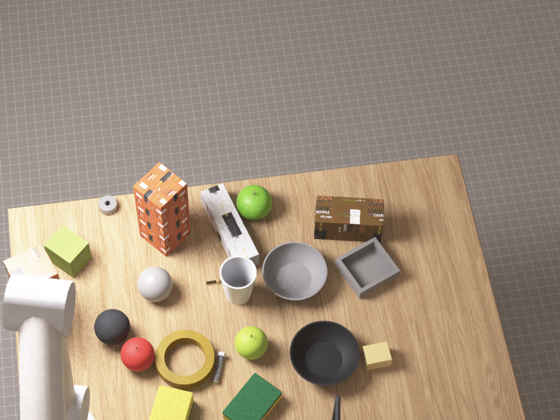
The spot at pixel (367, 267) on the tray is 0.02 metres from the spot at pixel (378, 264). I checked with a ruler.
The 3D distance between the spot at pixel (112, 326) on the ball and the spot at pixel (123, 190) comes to 0.83 metres.
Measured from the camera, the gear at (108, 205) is 2.3 metres away.
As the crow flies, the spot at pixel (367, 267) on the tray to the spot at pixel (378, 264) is 0.02 metres.
